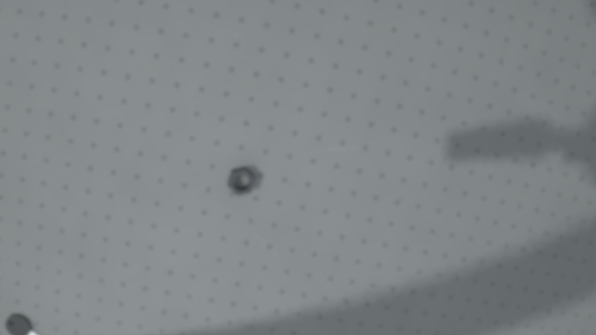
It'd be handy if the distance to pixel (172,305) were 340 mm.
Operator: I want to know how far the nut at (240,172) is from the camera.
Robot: Around 349 mm.
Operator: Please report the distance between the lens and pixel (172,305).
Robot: Around 375 mm.
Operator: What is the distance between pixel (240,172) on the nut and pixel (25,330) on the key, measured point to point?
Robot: Around 204 mm.
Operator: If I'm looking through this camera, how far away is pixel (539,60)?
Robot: Around 361 mm.
